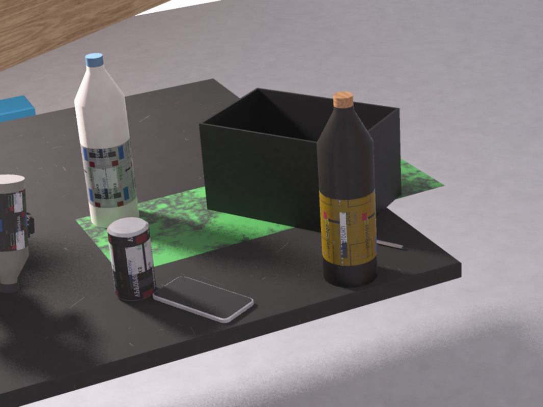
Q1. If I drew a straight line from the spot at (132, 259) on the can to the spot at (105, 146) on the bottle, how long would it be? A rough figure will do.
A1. Around 0.3 m

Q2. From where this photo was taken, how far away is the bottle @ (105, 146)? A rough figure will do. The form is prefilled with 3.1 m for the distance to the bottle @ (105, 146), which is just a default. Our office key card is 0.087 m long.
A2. Around 2.1 m

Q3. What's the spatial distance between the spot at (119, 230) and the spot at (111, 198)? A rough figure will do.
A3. Around 0.3 m

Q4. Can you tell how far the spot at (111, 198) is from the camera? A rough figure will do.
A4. Around 2.2 m

